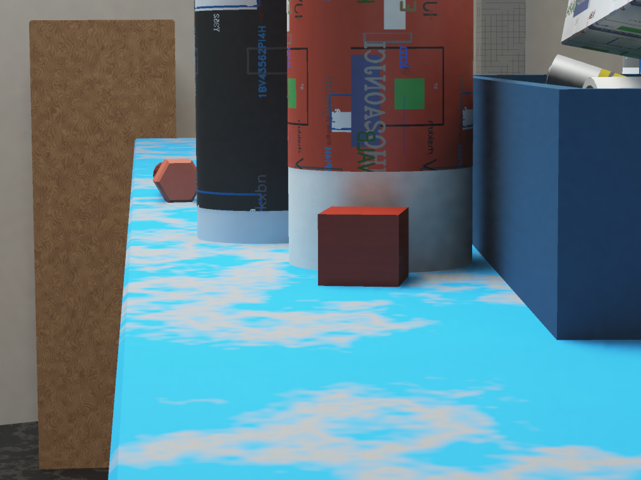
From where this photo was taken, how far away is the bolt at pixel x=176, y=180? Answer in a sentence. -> The distance from the camera to the bolt at pixel x=176, y=180 is 101.2cm.
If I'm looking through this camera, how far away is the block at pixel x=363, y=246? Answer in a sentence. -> The distance from the camera to the block at pixel x=363, y=246 is 63.9cm.
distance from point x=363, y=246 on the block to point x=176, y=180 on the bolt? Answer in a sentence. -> Measured in 3D, the distance from point x=363, y=246 on the block to point x=176, y=180 on the bolt is 38.8cm.
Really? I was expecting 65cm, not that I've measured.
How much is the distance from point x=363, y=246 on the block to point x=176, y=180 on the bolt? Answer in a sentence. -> In the real scene, point x=363, y=246 on the block and point x=176, y=180 on the bolt are separated by 38.8cm, point to point.
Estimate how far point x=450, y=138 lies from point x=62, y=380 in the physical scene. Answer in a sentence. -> The vector from point x=62, y=380 to point x=450, y=138 has a length of 302.6cm.
